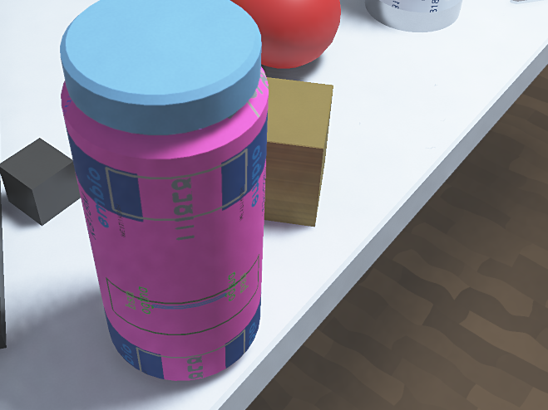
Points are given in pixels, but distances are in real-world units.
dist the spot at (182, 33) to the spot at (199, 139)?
approximately 3cm
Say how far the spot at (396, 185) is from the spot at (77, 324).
approximately 17cm
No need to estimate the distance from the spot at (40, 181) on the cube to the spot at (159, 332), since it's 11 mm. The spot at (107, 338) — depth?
approximately 33cm
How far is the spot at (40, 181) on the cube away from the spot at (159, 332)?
About 11cm, going by the photo. Is 11 mm a typo?
